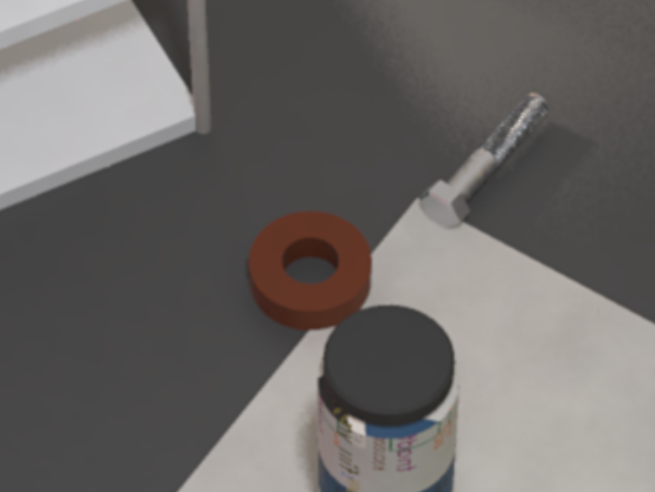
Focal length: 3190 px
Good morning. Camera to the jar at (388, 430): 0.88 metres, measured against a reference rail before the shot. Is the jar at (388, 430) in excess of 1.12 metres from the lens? No.
